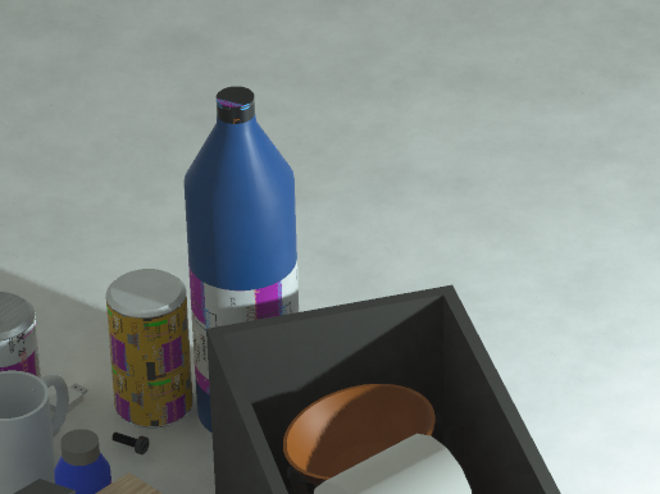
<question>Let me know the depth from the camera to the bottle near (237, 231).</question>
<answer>Approximately 8.3ft.</answer>
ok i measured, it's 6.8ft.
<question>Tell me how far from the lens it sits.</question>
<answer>6.8ft.</answer>
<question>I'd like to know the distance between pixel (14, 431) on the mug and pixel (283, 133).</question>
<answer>Approximately 1.6ft.</answer>
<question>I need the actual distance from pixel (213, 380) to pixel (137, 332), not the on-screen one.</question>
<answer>Approximately 0.3ft.</answer>
